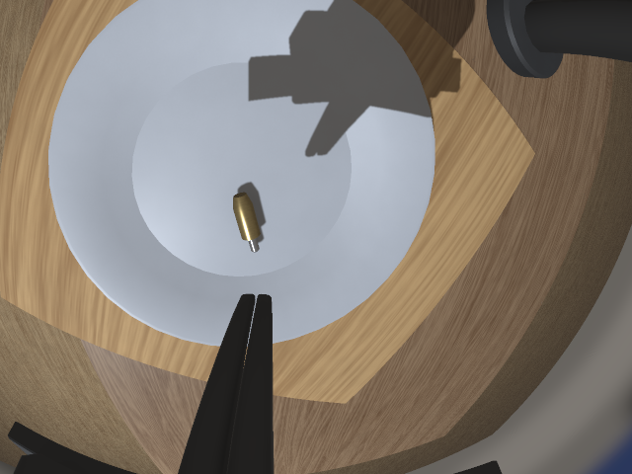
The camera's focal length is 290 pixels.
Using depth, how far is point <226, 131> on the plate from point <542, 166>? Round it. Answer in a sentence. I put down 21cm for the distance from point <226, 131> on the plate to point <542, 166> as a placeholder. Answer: The straight-line distance between point <226, 131> on the plate and point <542, 166> is 29cm.
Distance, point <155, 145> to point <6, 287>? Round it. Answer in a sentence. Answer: The segment joining point <155, 145> and point <6, 287> has a length of 20cm.
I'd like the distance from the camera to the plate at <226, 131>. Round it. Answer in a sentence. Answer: The plate at <226, 131> has a depth from the camera of 15cm.
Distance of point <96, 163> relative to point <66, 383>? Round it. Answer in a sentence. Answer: The segment joining point <66, 383> and point <96, 163> has a length of 193cm.
